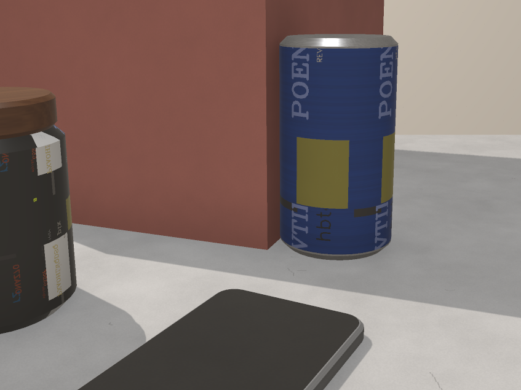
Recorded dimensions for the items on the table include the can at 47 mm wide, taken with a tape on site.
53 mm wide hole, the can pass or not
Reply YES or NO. YES
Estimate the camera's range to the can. That's 255 mm.
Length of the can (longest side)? It's 91 mm long.
